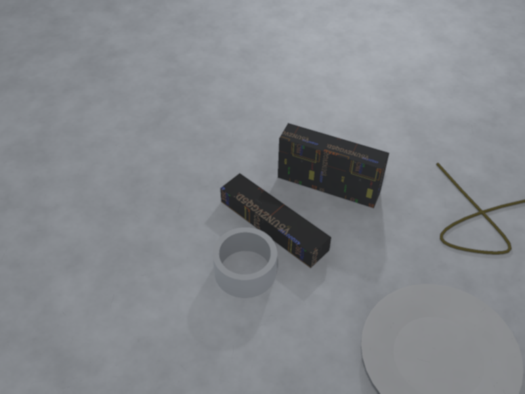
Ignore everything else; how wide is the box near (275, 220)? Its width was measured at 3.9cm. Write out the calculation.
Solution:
Actual size ≈ 3.9 cm (given)
No estimate is needed, so the answer is 3.9 cm.
